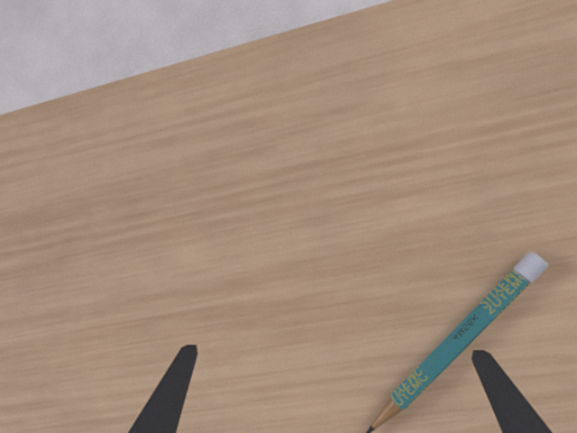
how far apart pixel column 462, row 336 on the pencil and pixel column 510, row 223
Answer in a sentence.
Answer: As the crow flies, pixel column 462, row 336 on the pencil to pixel column 510, row 223 is 5.8 centimeters.
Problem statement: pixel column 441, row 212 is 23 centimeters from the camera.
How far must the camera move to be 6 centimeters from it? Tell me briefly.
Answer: Going by the figure you gave, it's 17 centimeters.
